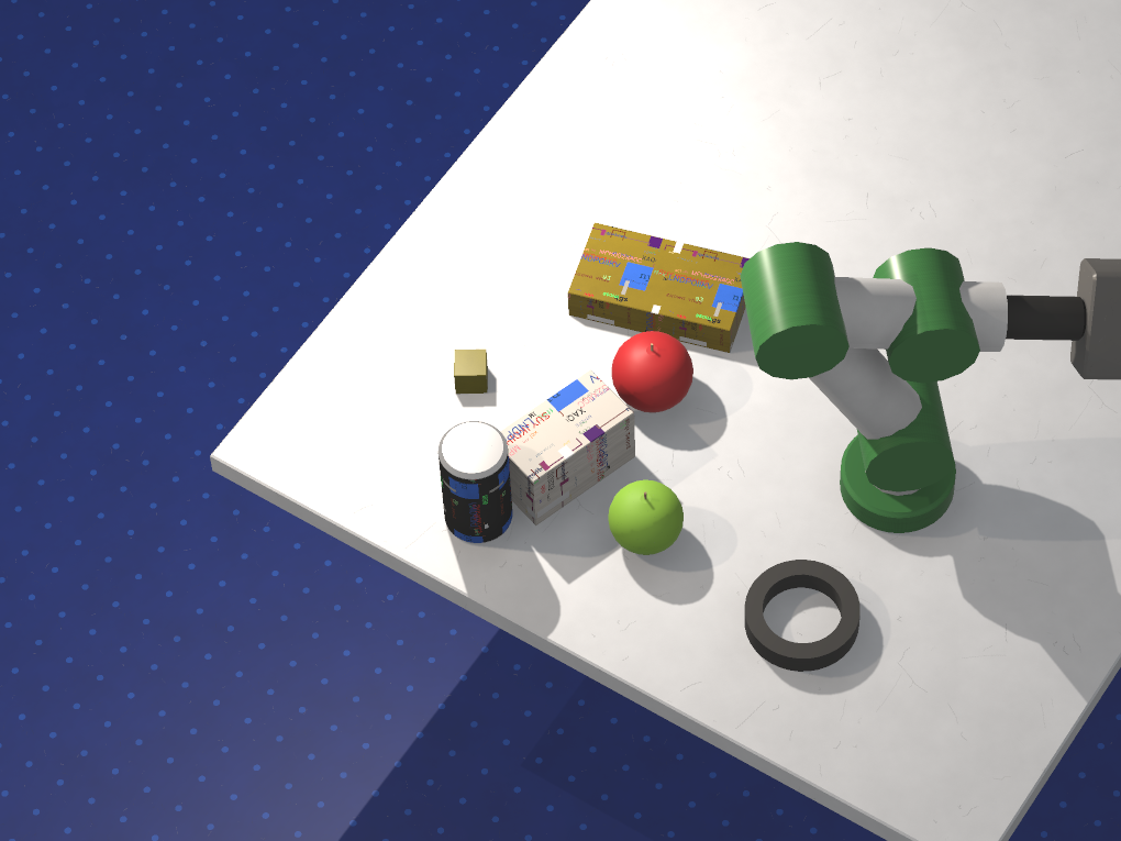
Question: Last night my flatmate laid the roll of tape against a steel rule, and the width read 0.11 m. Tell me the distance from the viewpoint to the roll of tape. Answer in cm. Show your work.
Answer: Physical size = 11.0 cm (as stated)
Endpoints: (744, 615), (859, 615)
Size in pixels = 859 - 744 = 115 px
Focal length ~ 3820 px
Depth = focal length * physical size / size in pixels = 3820 * 11.0 / 115 = 365.4 cm
